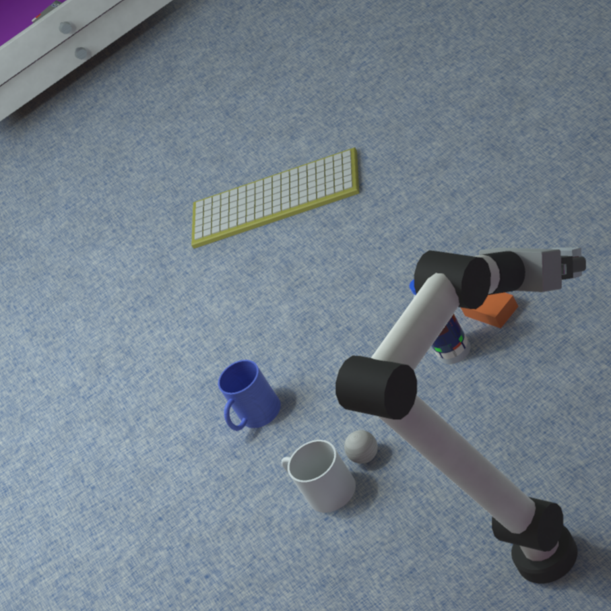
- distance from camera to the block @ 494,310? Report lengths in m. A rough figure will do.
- Its depth is about 3.4m.
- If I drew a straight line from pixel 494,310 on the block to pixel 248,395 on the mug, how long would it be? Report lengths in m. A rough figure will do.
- approx 0.5m
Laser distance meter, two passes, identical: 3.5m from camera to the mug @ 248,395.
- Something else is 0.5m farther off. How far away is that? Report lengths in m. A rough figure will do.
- It works out to 4m.
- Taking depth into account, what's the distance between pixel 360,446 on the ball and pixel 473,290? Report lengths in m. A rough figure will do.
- It comes to 0.6m.
